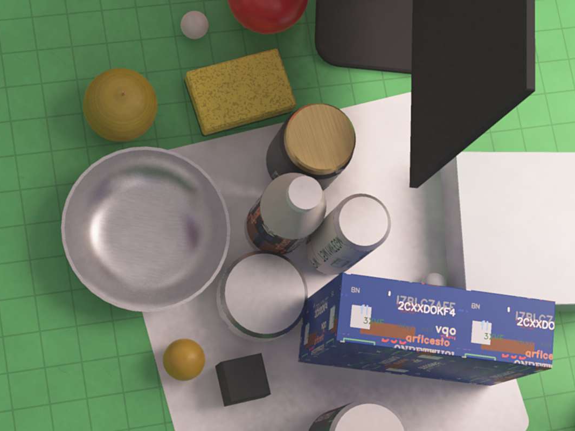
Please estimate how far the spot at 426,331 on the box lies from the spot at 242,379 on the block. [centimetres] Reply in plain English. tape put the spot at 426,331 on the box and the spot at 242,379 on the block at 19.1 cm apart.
19.1 cm
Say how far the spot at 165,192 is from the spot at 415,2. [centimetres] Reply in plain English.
Straight line: 30.6 cm.
